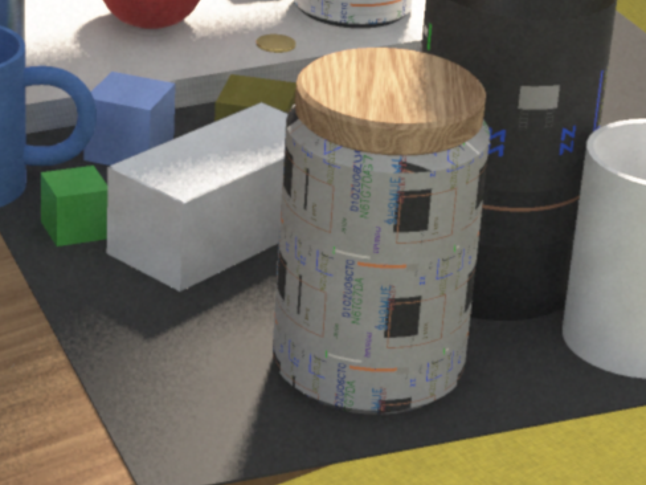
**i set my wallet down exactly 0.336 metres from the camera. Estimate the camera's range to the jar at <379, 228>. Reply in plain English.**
That's 0.857 metres.

